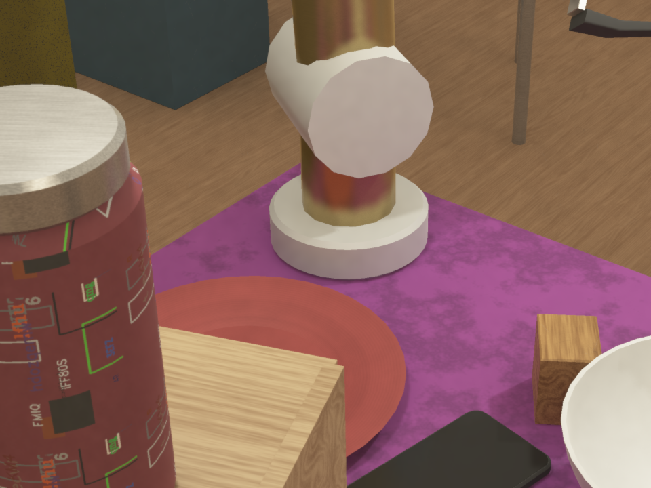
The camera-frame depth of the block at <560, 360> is 82 centimeters.
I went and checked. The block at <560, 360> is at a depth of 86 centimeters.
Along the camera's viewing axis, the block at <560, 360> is 86 centimeters out.
